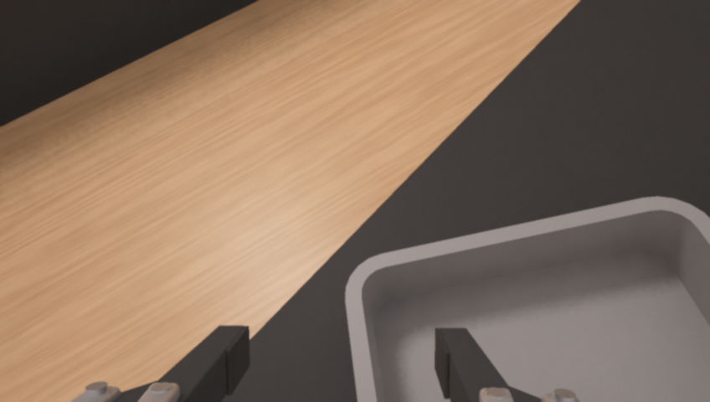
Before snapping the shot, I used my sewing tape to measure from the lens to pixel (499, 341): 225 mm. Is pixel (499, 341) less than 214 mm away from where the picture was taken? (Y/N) N
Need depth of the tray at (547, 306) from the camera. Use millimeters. Around 231 mm
